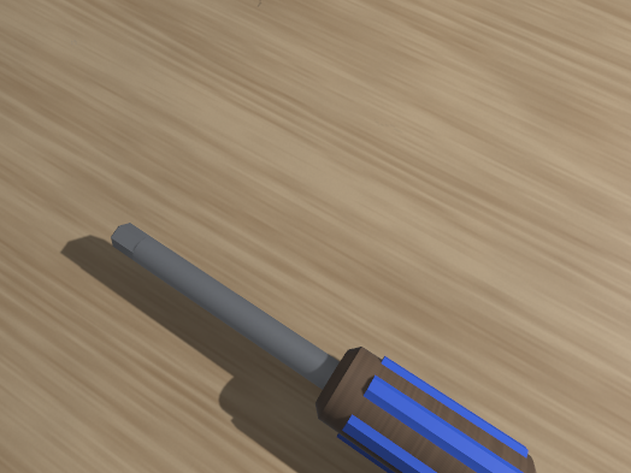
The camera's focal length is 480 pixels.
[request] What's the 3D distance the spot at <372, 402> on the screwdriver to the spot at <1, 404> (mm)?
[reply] Roughly 126 millimetres.
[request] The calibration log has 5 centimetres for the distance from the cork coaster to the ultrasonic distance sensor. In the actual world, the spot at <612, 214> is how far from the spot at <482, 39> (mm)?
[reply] The distance is about 77 millimetres.
